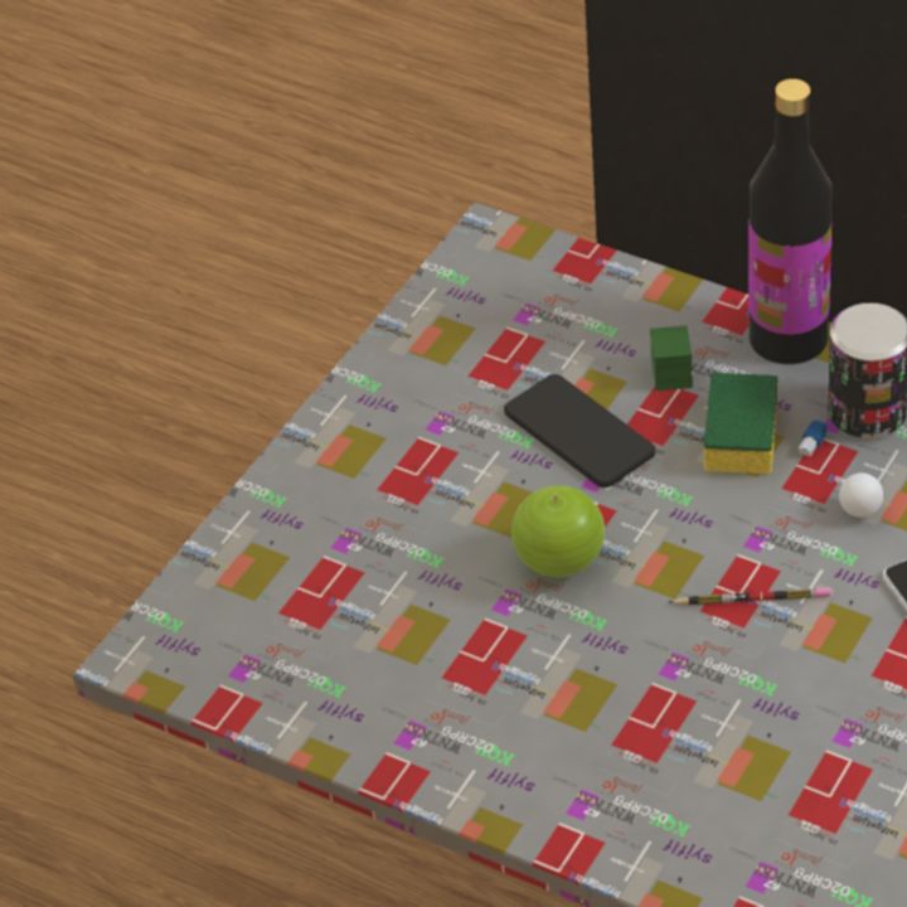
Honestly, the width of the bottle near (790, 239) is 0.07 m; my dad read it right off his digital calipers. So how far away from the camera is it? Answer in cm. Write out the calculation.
True size: about 7.0 cm (as stated)
Endpoints: (750, 222), (830, 222)
Apparent size = 830 - 750 = 80 px
Focal length: about 2850 px
Distance = focal length * true size / apparent size = 2850 * 7.0 / 80 = 249.4 cm
